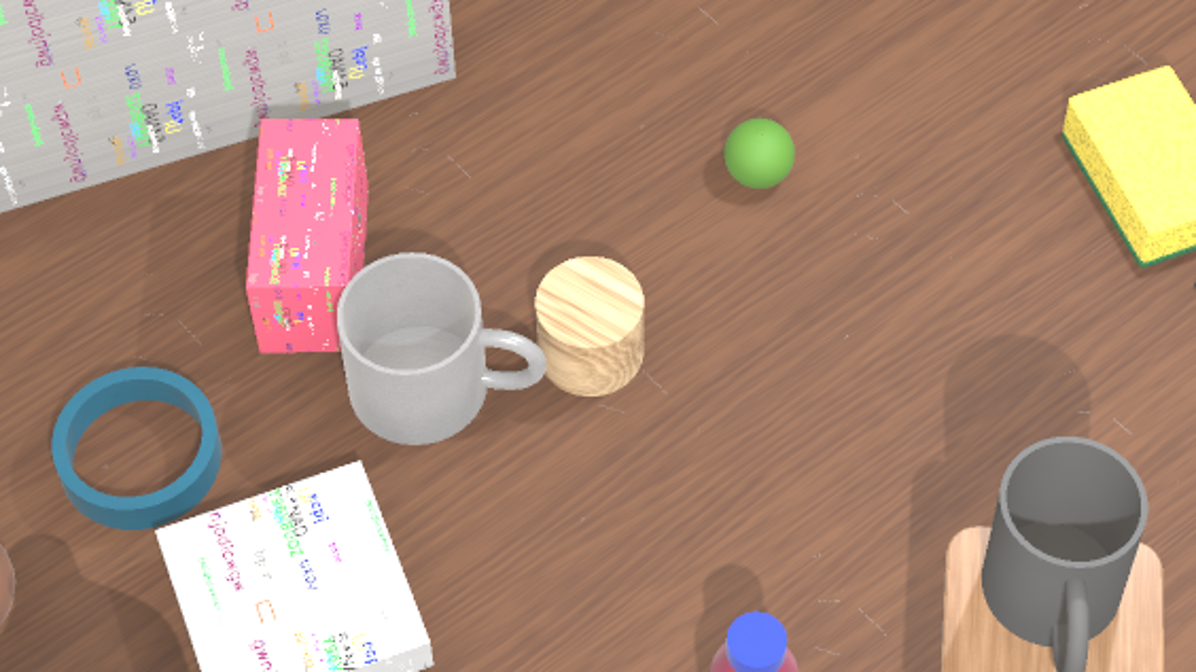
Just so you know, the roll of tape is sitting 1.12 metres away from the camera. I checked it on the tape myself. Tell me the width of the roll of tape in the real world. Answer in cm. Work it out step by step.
Depth ≈ 112.0 cm (from the question)
Opposite edges: (58, 474), (215, 422)
Size in pixels = √((215 - 58)² + (474 - 422)²) = 165 px
Focal length ≈ 2750 px
Real size = depth × size in pixels / focal length = 112.0 × 165 / 2750 = 6.7 cm
